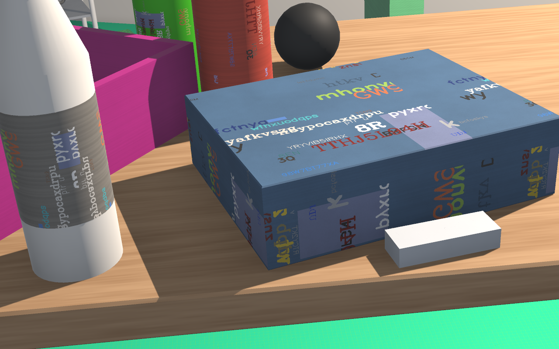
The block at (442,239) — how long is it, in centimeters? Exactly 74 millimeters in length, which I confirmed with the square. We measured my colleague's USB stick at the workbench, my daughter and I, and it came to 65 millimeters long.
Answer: 7.4 cm
